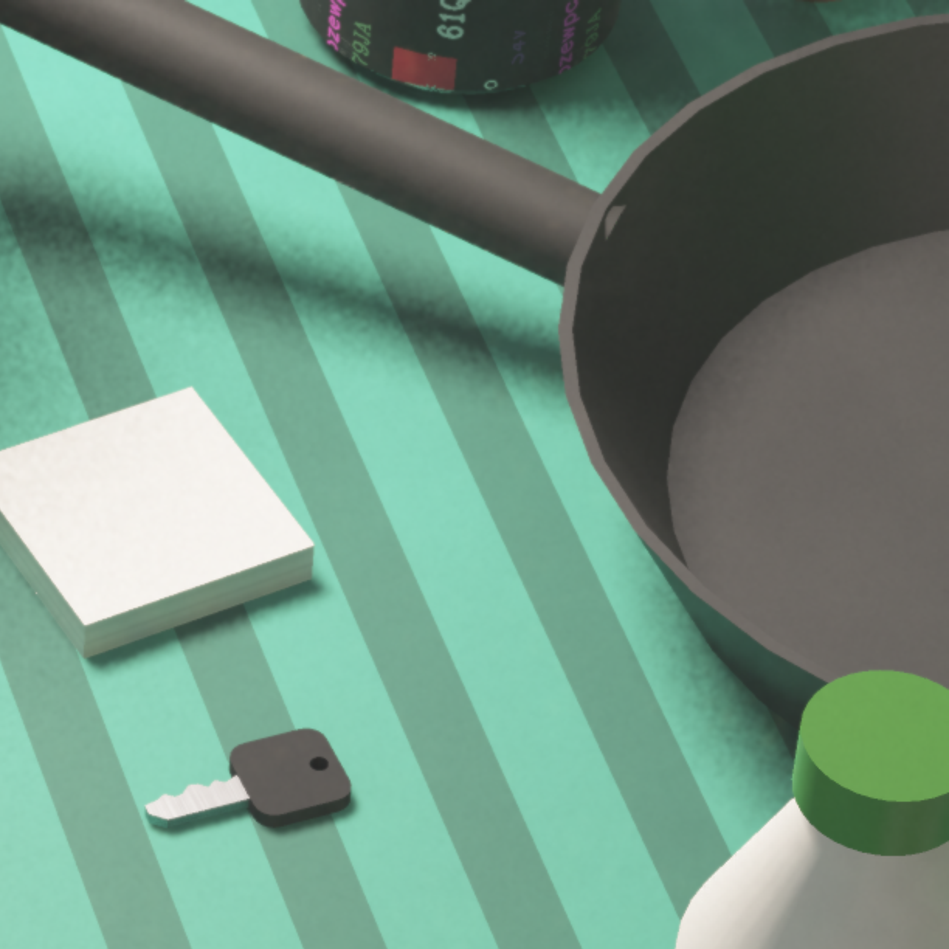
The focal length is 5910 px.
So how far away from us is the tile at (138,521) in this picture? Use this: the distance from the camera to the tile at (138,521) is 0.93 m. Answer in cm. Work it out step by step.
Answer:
Depth = 93.0 cm (given)
There's nothing to calculate: the depth is 93.0 cm.
